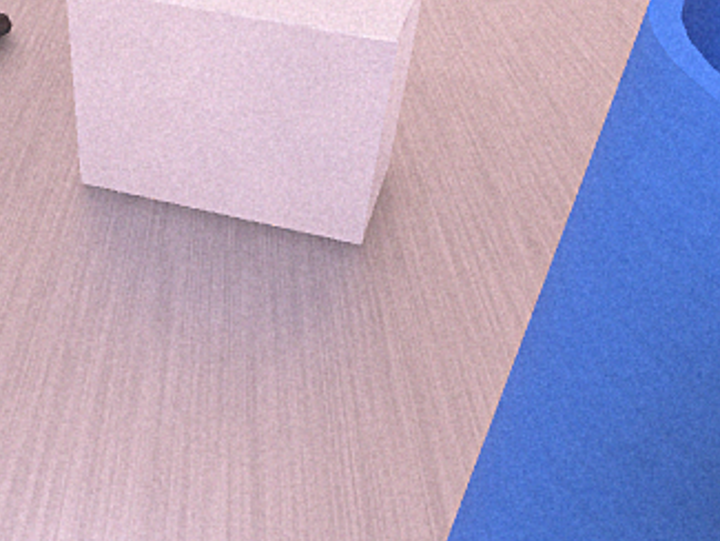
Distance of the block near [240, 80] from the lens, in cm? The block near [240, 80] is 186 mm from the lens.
18.6 centimeters
